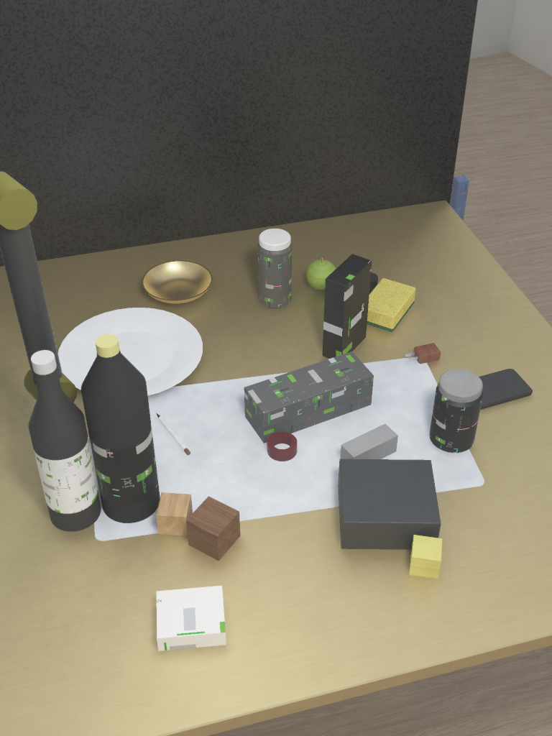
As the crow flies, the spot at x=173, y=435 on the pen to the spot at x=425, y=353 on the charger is 0.5 meters.
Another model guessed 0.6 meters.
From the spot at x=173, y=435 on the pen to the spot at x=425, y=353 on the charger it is 0.5 meters.
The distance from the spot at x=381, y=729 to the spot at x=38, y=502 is 1.1 meters.
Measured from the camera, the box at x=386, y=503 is 1.3 meters away.
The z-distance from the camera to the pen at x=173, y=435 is 1.5 meters.
